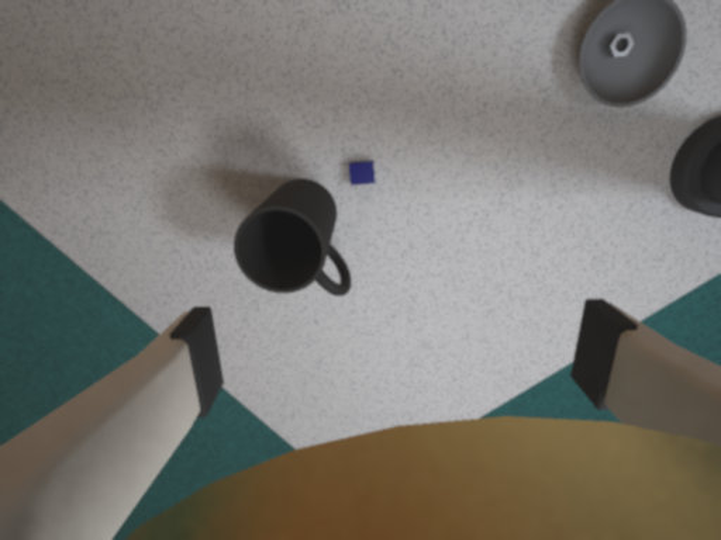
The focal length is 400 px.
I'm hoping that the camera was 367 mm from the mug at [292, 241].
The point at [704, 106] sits 350 mm from the camera.
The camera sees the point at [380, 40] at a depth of 335 mm.
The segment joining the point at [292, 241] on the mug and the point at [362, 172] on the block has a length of 97 mm.
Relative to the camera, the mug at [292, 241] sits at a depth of 396 mm.
